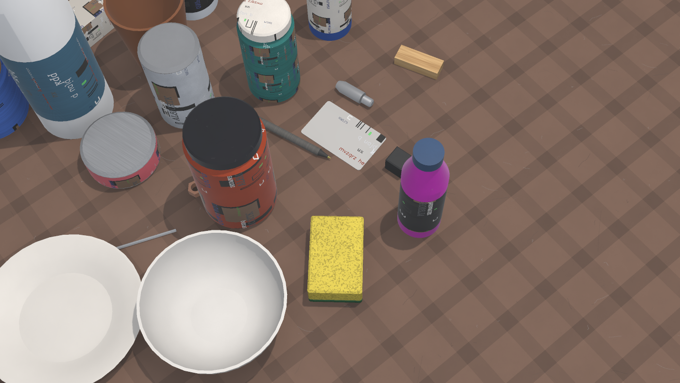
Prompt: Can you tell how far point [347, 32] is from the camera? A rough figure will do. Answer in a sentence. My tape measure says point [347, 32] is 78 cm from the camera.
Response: Seen from the camera, point [347, 32] lies at a depth of 78 cm.

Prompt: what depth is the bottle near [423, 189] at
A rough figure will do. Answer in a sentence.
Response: In camera coordinates, the bottle near [423, 189] has a depth of 62 cm.

